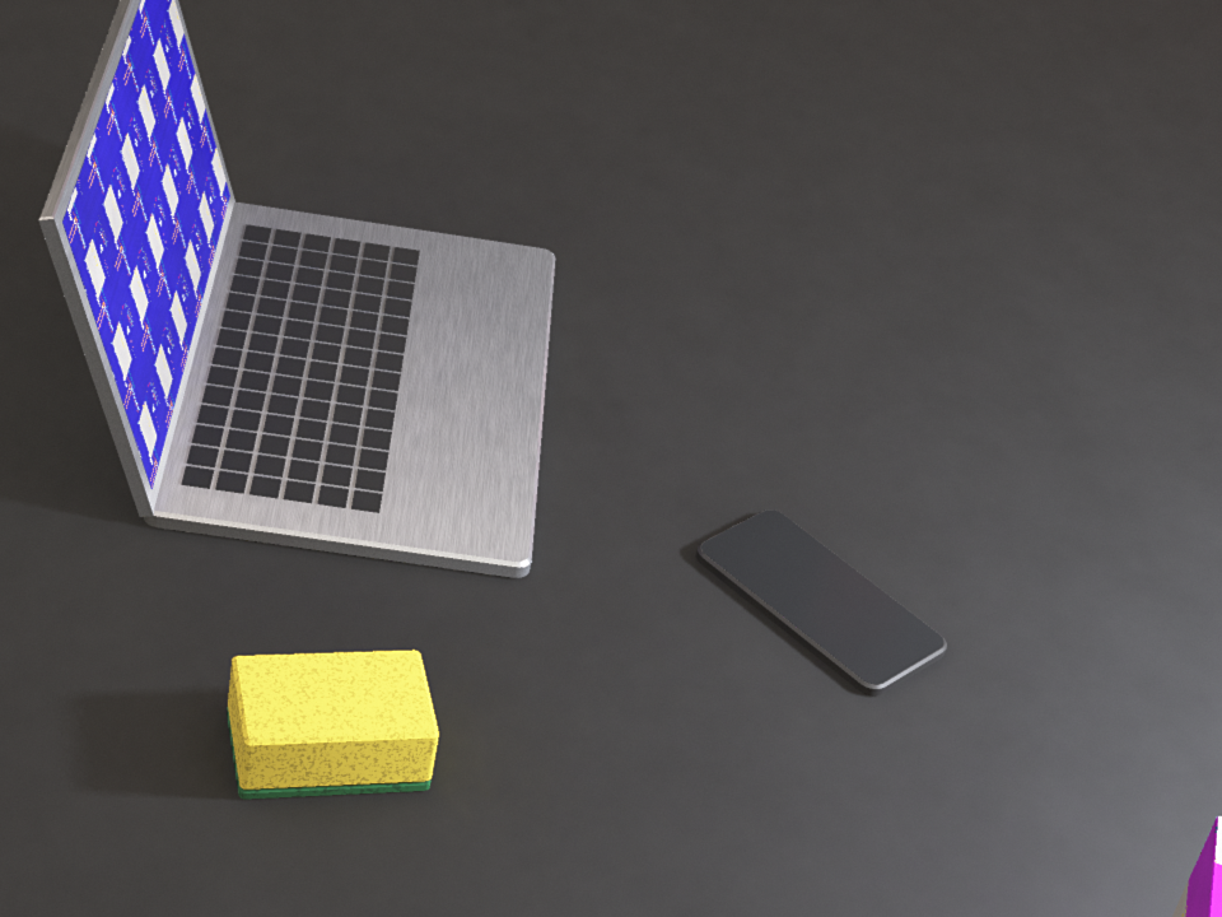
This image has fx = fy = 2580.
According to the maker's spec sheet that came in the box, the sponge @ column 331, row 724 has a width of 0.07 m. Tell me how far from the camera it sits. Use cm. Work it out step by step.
Physical size = 7.0 cm (as stated)
Edges: (329, 653), (335, 793)
Size in pixels = √((335 − 329)² + (793 − 653)²) = 140 px
Distance = focal length × physical size ÷ size in pixels = 2580 × 7.0 ÷ 140 = 129.0 cm
